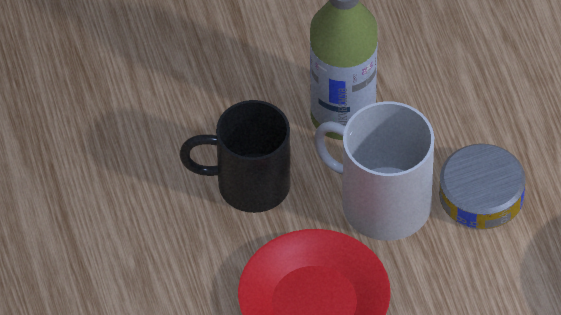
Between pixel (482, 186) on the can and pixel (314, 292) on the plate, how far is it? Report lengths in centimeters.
about 20 centimeters
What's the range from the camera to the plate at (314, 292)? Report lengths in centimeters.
about 346 centimeters
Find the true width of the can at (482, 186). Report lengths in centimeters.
about 8 centimeters
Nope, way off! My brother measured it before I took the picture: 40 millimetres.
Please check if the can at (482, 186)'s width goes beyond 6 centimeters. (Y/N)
N
